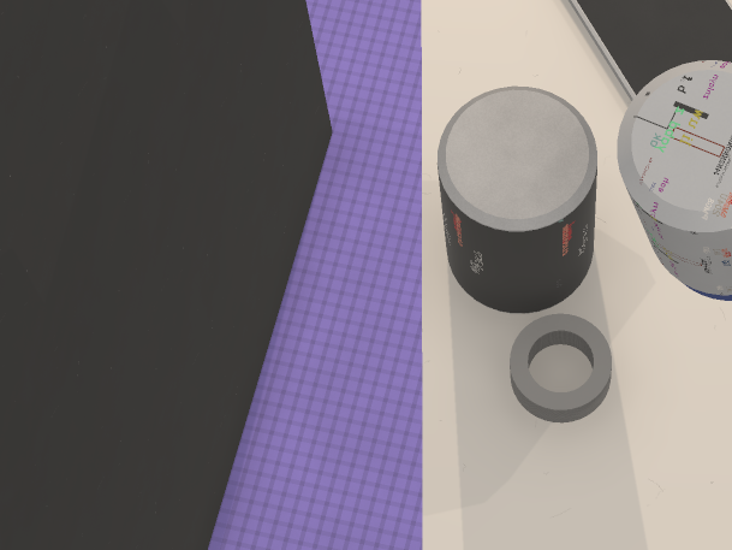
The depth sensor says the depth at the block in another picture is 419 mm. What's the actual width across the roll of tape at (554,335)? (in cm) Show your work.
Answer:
Distance from the camera ≈ 105.4 cm
Edge pixels: (510, 368), (611, 368)
Span in pixels = 611 − 510 = 101 px
Focal length ≈ 2180 px
True span = distance from the camera × span in pixels ÷ focal length = 105.4 × 101 ÷ 2180 = 4.9 cm
